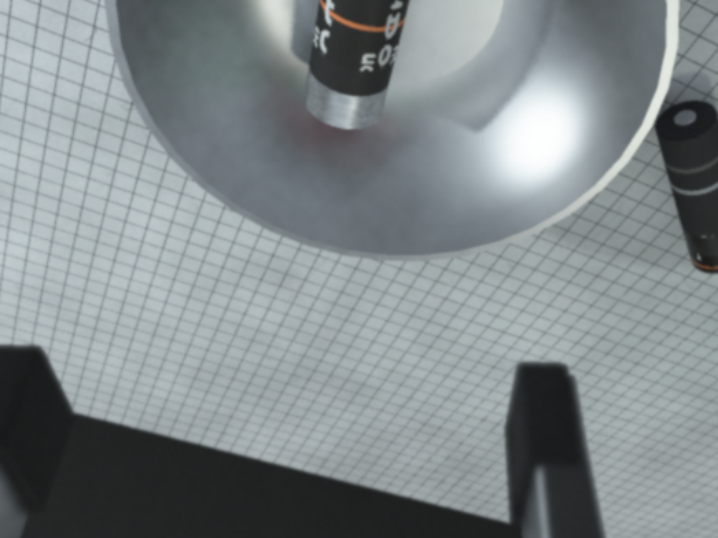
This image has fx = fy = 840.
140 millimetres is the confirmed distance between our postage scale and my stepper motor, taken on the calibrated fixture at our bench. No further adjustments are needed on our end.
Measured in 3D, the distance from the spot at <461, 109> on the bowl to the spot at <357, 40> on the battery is 57 millimetres.
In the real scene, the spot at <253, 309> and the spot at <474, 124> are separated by 149 millimetres, point to point.
